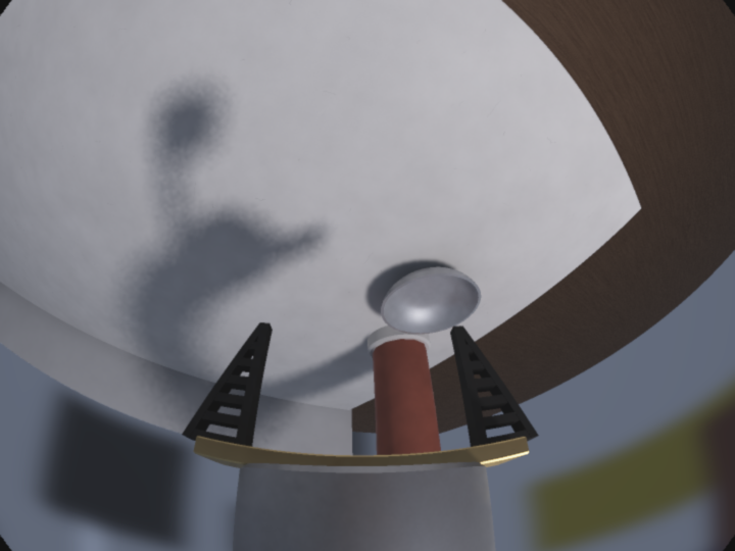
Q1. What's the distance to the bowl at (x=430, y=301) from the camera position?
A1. 32.5 cm

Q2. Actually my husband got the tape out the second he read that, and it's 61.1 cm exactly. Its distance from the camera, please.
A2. 61.1 cm

